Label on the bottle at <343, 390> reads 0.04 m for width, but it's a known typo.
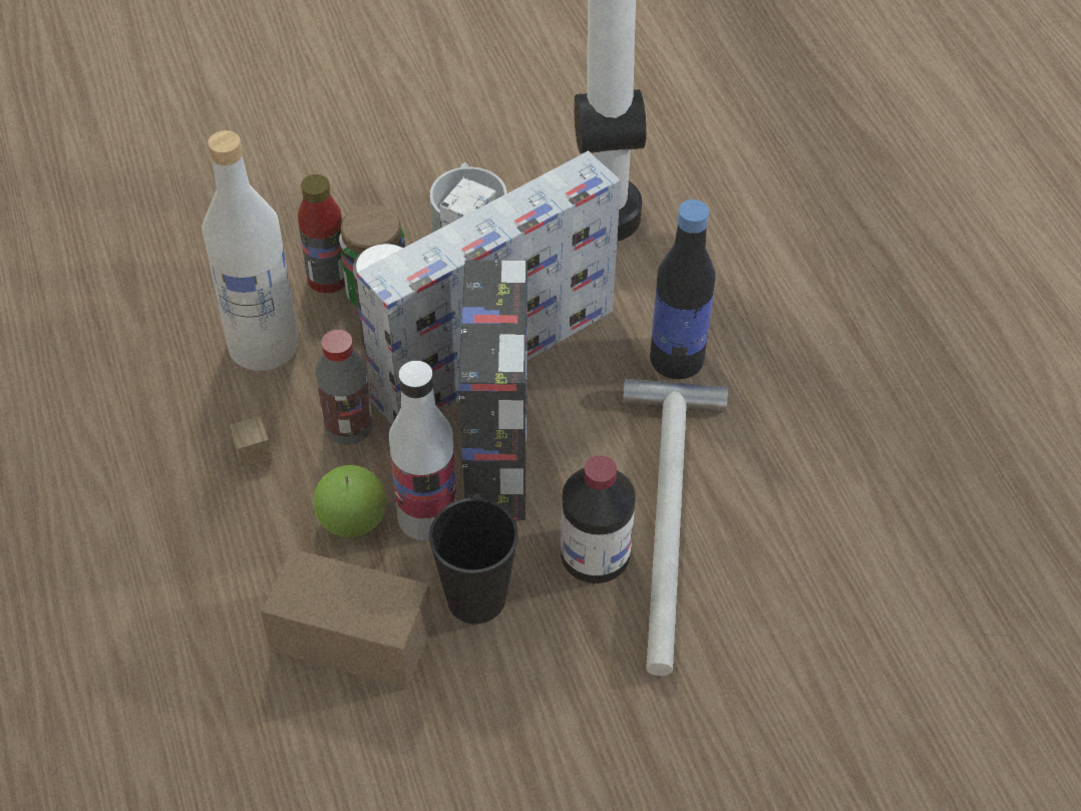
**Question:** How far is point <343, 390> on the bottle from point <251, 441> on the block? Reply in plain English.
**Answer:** Around 0.12 m.

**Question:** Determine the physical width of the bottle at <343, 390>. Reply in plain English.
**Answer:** I'd estimate 0.05 m.

